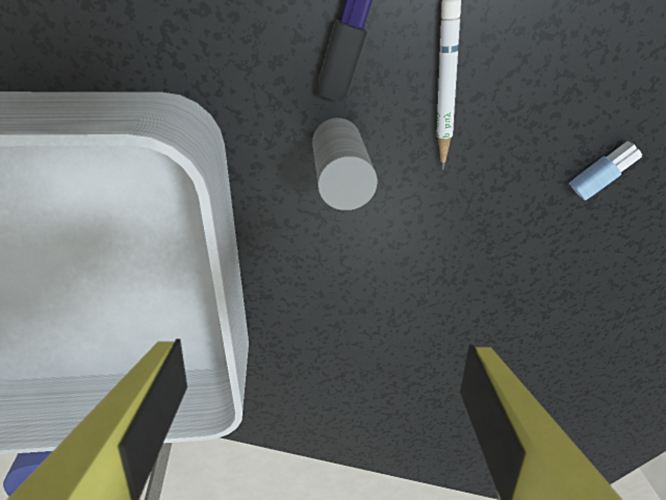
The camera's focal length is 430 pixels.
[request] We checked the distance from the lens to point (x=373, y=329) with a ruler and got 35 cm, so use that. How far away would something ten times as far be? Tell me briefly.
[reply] It works out to 350 cm.
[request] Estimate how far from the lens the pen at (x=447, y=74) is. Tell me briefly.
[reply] 23 cm from the camera.
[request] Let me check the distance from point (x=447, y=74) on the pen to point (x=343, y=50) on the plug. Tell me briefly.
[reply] I get 5.8 cm.
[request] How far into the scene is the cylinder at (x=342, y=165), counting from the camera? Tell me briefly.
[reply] 20.4 cm from the camera.
